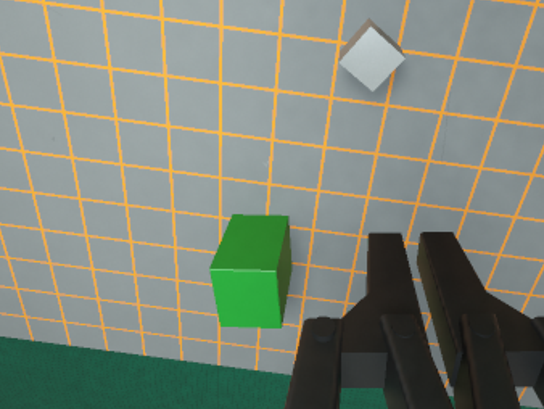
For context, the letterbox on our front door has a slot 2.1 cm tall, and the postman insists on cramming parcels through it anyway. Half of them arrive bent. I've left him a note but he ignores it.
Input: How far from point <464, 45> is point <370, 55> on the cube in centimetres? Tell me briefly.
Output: Close to 5.6 cm.
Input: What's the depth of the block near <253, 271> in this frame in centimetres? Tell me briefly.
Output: The depth is 24 cm.
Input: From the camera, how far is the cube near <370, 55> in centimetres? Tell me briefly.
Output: The depth is 18.6 cm.
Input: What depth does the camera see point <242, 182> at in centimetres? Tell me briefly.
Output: About 27 cm from the camera.
